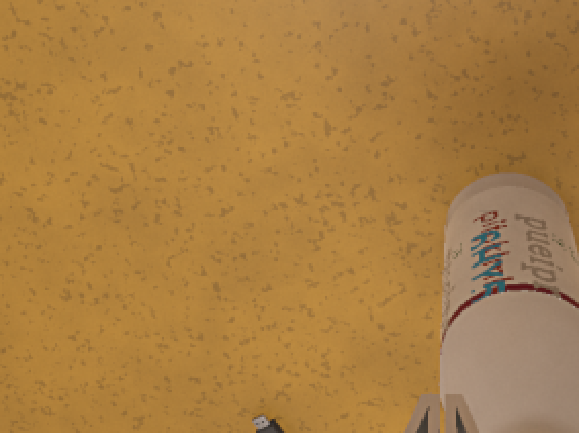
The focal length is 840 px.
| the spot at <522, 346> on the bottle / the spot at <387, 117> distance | 14.2 centimetres. |
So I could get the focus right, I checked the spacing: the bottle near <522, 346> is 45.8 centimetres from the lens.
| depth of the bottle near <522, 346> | 45.8 centimetres. |
